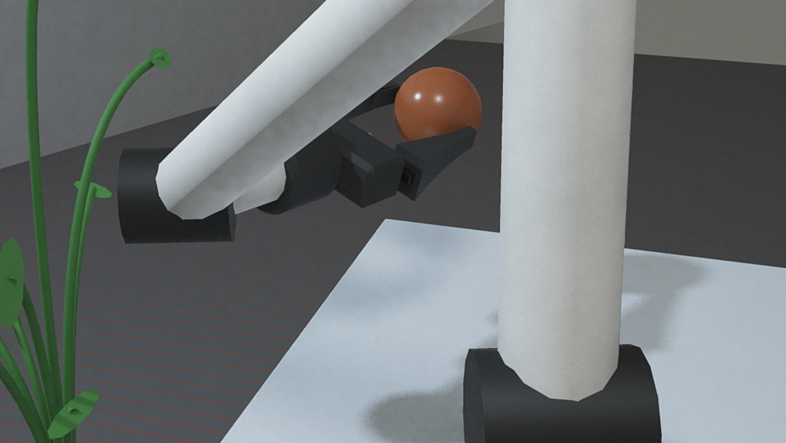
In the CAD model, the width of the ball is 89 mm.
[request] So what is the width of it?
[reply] 89 mm
